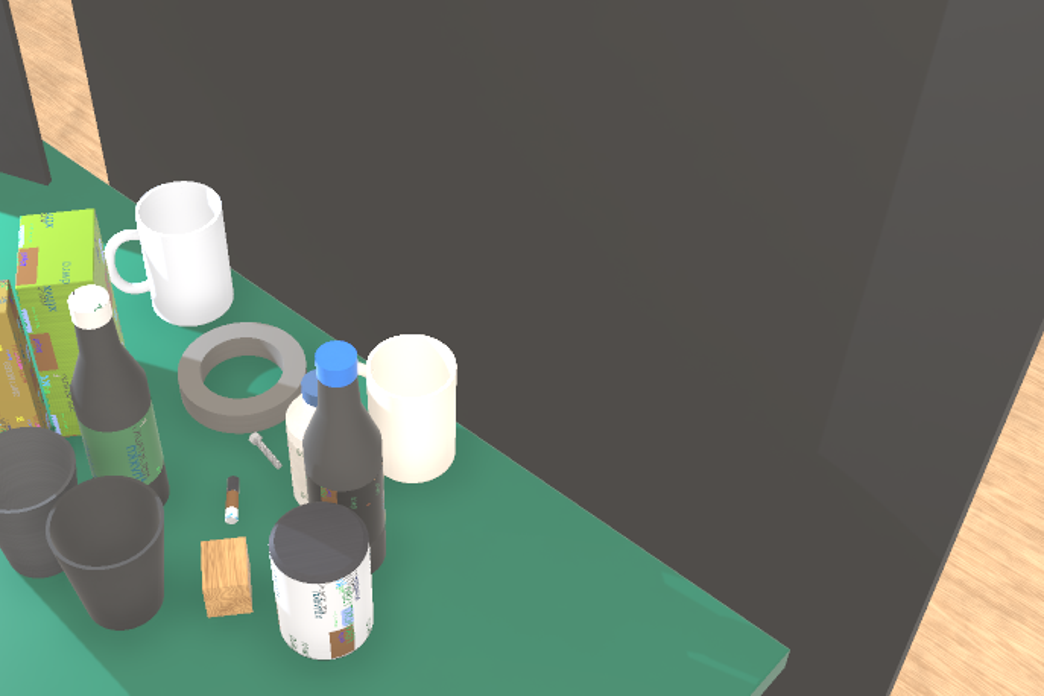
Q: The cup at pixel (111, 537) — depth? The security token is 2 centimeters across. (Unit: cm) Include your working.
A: Real size: about 8.8 cm
Endpoints: (53, 553), (163, 553)
Size in pixels = 163 - 53 = 110 px
Focal length: about 1450 px
Depth = focal length * real size / size in pixels = 1450 * 8.8 / 110 = 116.0 cm
